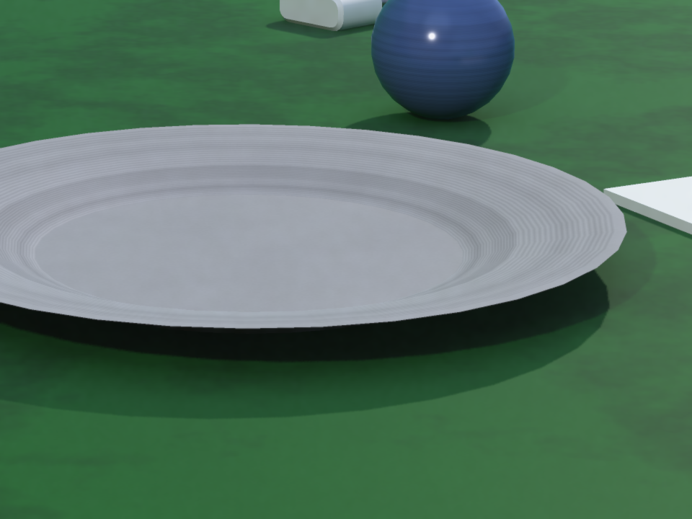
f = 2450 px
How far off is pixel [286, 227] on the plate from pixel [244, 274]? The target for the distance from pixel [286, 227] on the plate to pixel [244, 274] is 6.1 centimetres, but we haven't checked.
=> 4.9 centimetres
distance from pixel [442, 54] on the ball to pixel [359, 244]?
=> 15.8 centimetres
